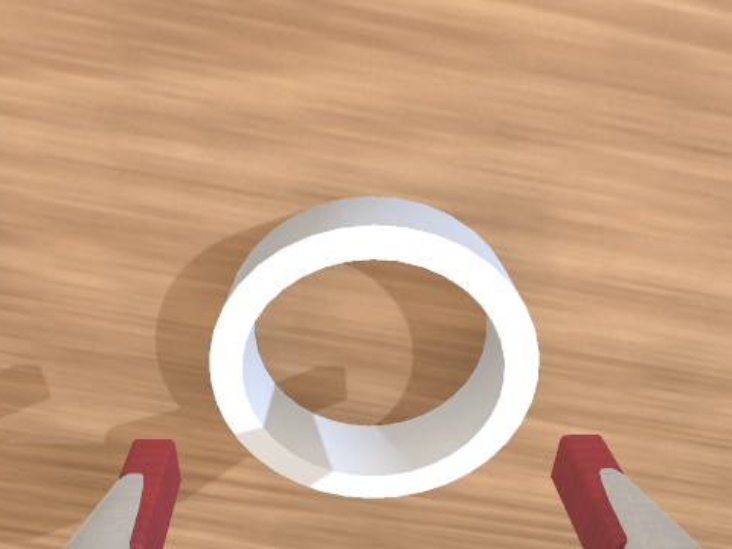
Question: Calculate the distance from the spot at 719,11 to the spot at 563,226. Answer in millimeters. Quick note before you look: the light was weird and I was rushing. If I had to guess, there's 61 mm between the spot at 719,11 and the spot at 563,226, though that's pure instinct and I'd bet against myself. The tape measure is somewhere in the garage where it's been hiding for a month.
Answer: 64 mm.

